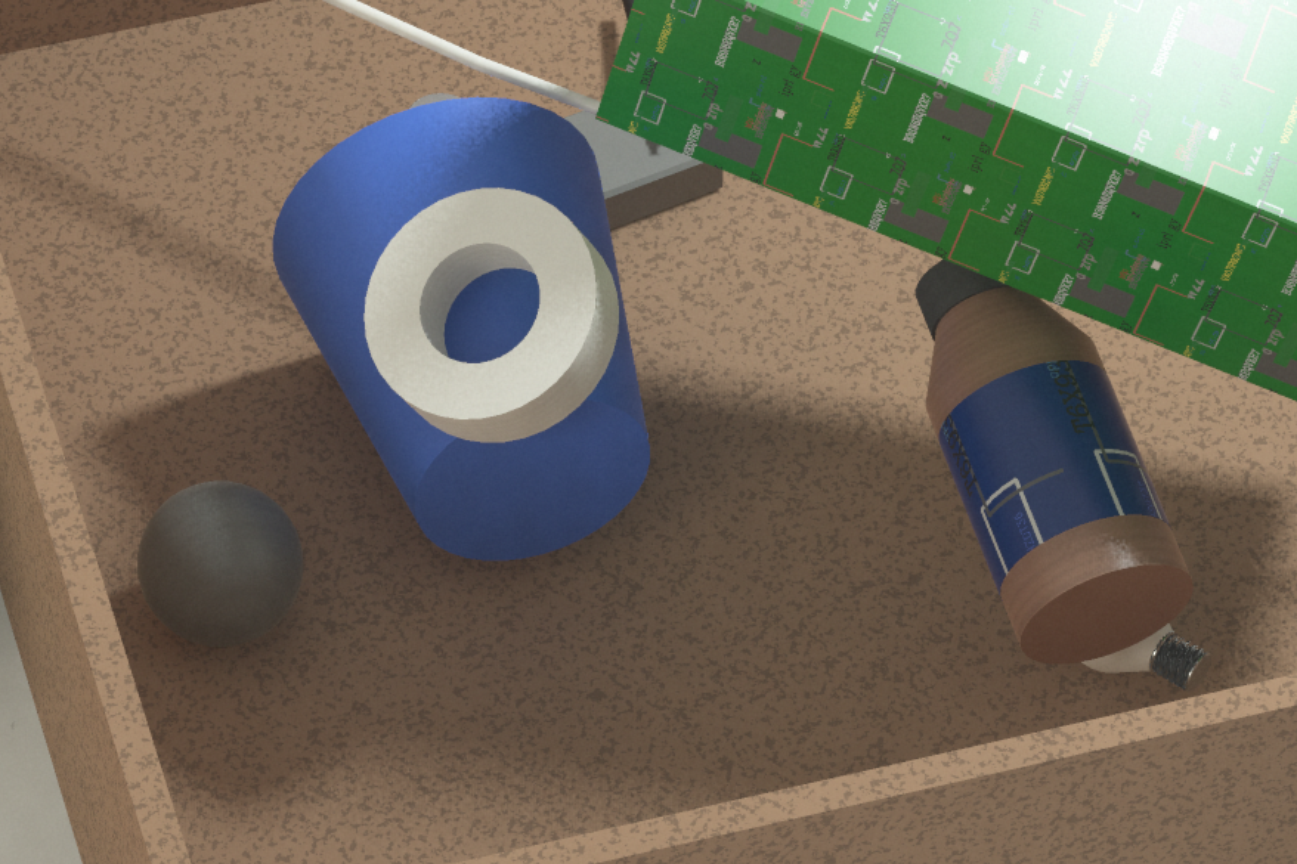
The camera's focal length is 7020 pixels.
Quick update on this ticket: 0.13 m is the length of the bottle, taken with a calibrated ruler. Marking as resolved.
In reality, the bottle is 0.06 m wide.
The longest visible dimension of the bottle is 0.13 m.
